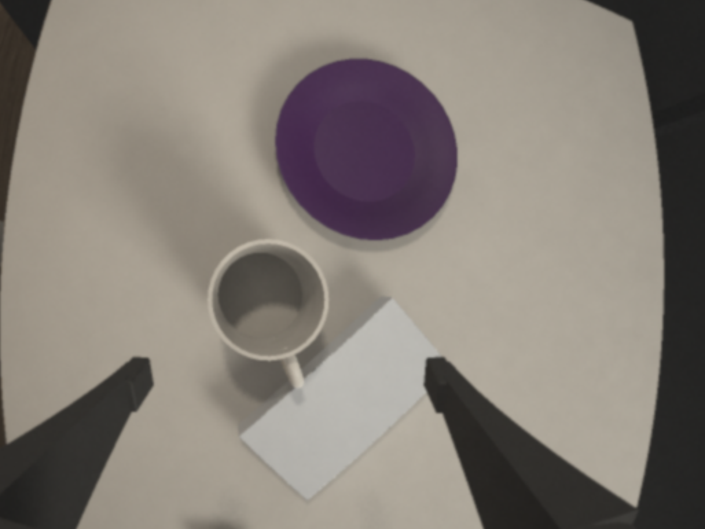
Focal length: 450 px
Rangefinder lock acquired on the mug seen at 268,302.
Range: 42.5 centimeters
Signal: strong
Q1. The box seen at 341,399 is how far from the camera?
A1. 40.8 centimeters.

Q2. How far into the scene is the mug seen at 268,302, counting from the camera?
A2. 42.5 centimeters.

